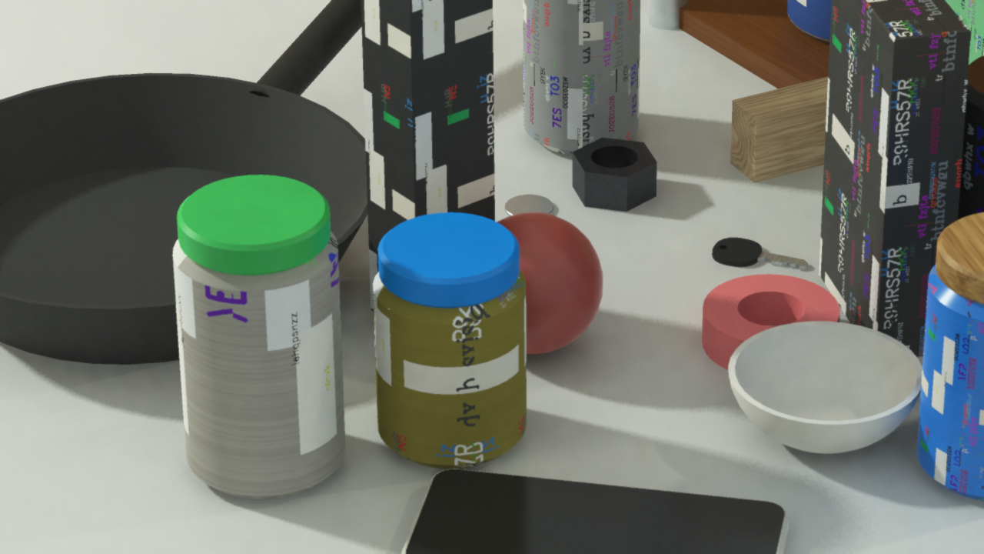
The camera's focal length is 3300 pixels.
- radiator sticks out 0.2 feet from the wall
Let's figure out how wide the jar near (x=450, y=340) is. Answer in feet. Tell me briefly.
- Approximately 0.2 feet.
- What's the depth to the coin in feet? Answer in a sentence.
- I'd estimate 5.5 feet.
